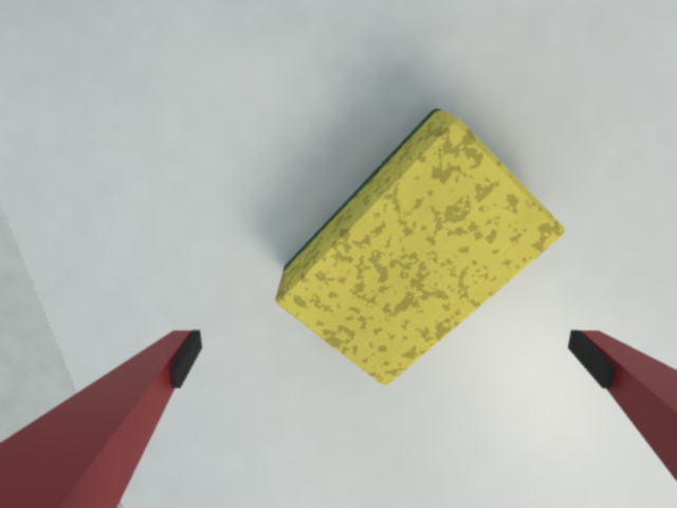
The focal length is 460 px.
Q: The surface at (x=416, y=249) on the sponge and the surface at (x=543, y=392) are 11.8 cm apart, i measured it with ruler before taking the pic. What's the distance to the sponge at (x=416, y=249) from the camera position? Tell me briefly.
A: The camera is 16.6 cm from the sponge at (x=416, y=249).
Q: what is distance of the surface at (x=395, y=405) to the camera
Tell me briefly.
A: Depth: 23.1 cm.
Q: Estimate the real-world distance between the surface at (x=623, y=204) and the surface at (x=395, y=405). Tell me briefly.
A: I get 13.7 cm.
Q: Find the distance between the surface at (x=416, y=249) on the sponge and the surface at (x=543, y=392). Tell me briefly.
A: 11.8 cm, as you mentioned.
